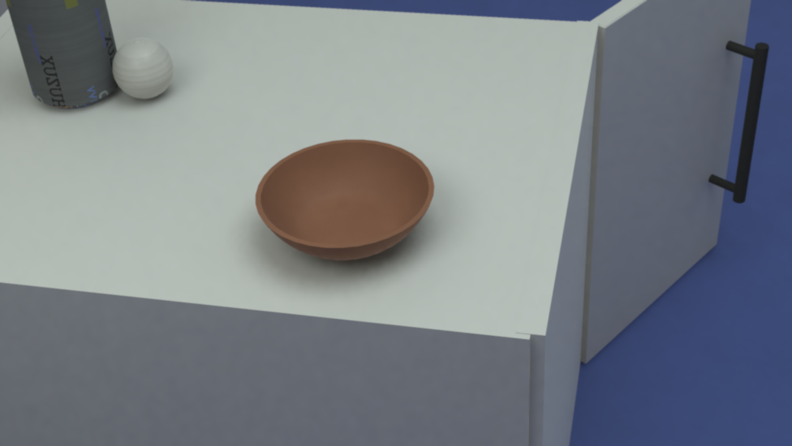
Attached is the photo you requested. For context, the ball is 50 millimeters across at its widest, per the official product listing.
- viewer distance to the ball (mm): 1005
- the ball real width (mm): 50
